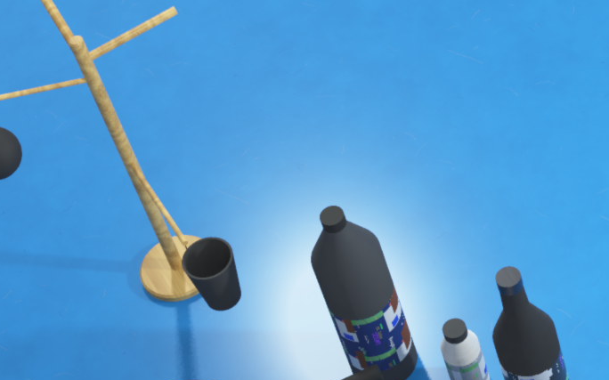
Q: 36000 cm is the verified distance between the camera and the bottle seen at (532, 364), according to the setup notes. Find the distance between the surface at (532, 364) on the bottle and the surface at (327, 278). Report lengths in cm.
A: Close to 27 cm.
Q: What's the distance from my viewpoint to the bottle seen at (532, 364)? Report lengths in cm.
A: About 293 cm, going by the photo. Is 36000 cm a typo?
